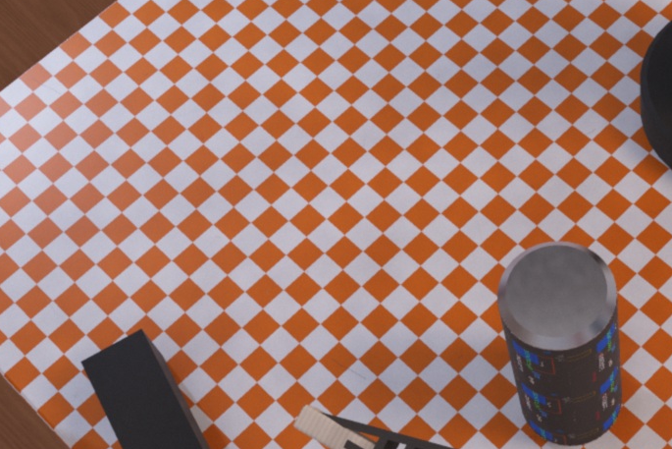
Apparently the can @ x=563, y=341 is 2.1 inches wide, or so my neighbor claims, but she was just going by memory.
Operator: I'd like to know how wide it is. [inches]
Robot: 2 inches.
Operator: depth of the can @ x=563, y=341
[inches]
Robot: 24.1 inches.
